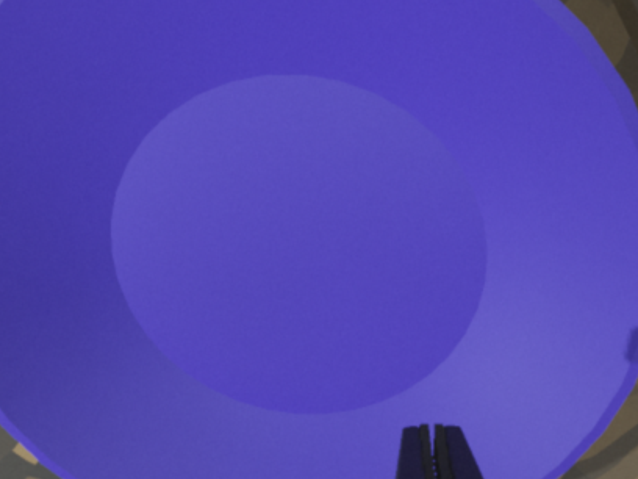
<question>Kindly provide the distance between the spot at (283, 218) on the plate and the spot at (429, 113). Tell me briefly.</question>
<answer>Just about 44 mm.</answer>
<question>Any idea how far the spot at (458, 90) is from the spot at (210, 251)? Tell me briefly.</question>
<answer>I'd say 75 mm.</answer>
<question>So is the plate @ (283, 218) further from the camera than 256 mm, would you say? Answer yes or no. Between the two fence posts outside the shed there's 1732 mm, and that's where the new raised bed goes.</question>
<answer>no</answer>
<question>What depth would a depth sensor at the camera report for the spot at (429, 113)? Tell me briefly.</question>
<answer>Around 158 mm.</answer>
